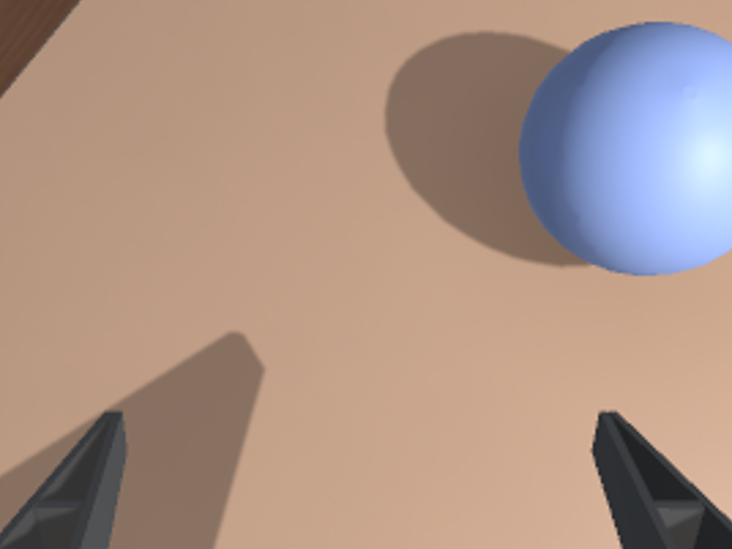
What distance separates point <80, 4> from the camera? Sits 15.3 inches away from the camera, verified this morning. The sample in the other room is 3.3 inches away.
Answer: 15.3 inches
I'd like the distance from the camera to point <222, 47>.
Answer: 15.1 inches
